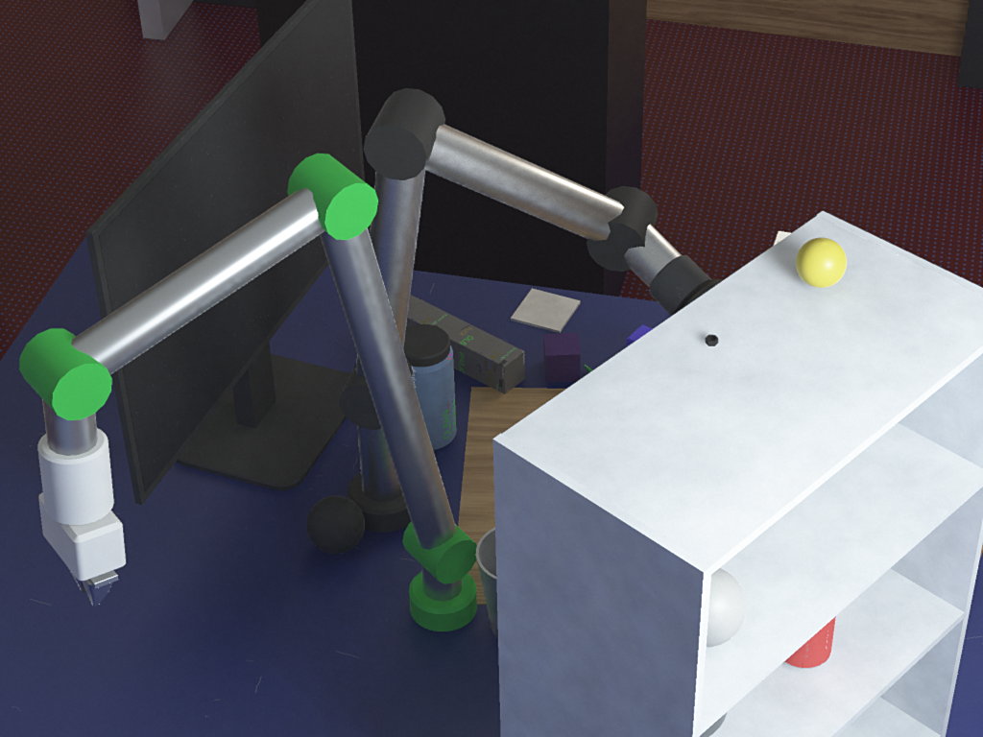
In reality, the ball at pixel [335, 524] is 0.06 metres wide.
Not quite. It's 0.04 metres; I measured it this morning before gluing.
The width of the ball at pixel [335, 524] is 0.04 metres.
